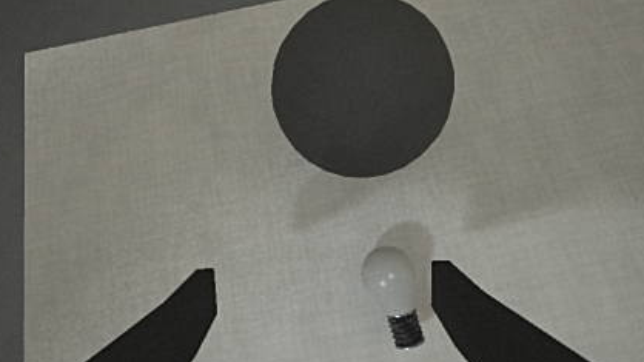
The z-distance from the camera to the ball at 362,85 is 9.5 cm.
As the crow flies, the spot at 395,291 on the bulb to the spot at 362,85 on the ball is 7.6 cm.
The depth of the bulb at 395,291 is 12.8 cm.
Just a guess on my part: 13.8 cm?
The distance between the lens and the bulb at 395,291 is 12.8 cm.
